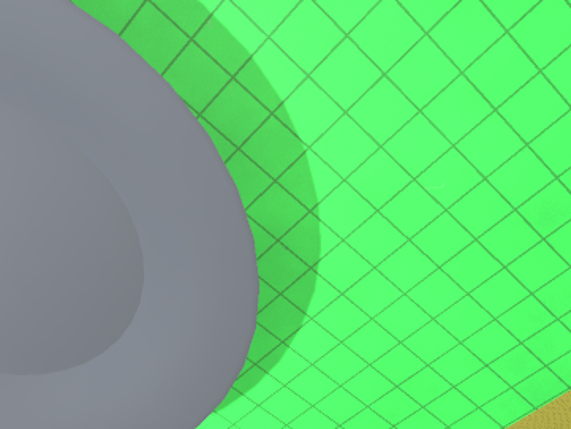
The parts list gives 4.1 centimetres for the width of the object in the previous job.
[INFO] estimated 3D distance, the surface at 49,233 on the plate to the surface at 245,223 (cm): 10
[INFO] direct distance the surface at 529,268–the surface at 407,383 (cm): 9
